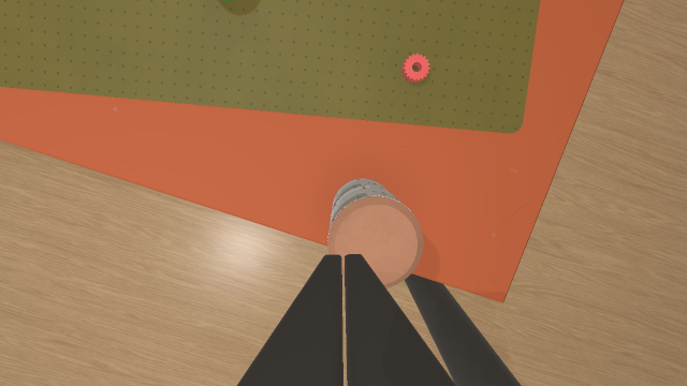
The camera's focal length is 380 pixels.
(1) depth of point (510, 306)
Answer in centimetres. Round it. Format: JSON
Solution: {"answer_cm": 118}
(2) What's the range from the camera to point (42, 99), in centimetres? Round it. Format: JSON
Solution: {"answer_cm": 32}
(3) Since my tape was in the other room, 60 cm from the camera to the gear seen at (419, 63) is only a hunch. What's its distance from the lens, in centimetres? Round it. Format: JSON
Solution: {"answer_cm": 31}
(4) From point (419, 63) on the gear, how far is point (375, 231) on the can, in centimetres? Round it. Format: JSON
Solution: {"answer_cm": 18}
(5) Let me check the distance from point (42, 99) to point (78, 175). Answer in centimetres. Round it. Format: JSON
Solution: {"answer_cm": 96}
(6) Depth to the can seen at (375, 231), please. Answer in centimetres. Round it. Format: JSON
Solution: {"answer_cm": 20}
